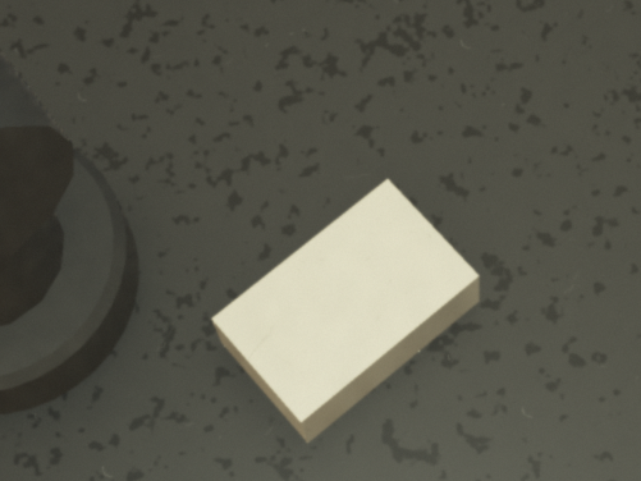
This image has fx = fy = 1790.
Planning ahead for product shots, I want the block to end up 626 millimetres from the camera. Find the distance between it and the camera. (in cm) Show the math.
Actual size ≈ 5.8 cm
Endpoints: (300, 249), (398, 368)
Size in the image = sqrt((398 - 300)^2 + (368 - 249)^2) = 154 px
Depth = focal length * actual size / size in the image = 1790 * 5.8 / 154 = 67.4 cm
